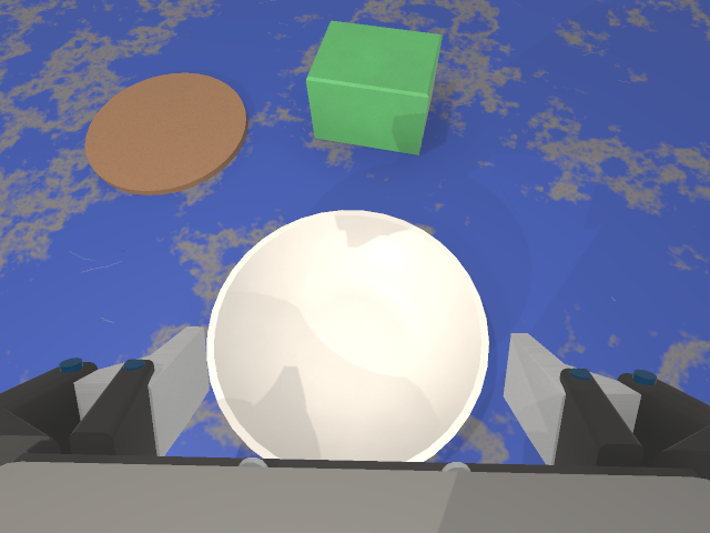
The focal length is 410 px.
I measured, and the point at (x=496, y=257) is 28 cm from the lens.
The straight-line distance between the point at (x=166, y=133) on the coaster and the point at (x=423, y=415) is 29 cm.
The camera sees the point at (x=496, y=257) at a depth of 28 cm.
